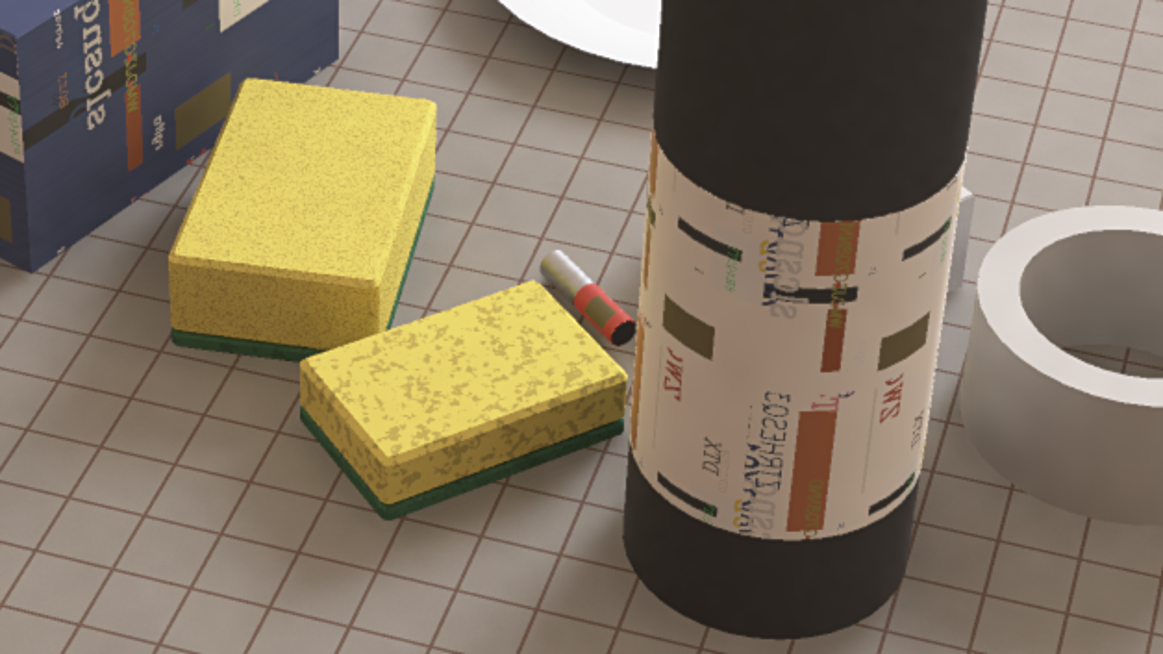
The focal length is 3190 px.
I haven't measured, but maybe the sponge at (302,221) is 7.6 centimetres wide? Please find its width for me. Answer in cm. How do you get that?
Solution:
Depth ≈ 106.3 cm
Edges: (190, 208), (418, 238)
Size in pixels = √((418 − 190)² + (238 − 208)²) = 230 px
True size = depth × size in pixels / focal length = 106.3 × 230 / 3190 = 7.7 cm
